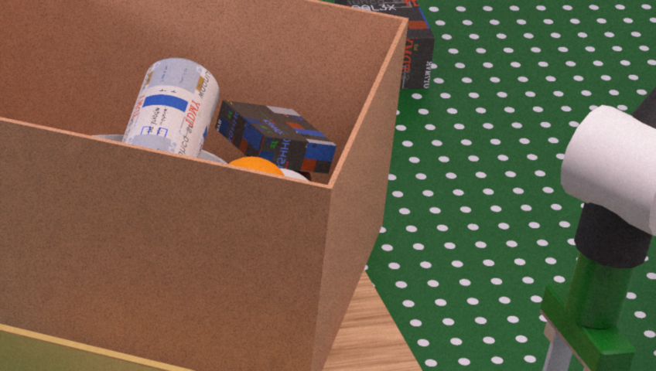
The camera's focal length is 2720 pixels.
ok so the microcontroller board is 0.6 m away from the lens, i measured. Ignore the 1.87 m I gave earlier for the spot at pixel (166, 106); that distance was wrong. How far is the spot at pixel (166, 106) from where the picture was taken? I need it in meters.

roughly 2.29 m

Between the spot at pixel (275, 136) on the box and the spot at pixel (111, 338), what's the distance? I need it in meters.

roughly 0.23 m

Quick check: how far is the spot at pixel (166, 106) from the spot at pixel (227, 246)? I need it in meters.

roughly 0.15 m

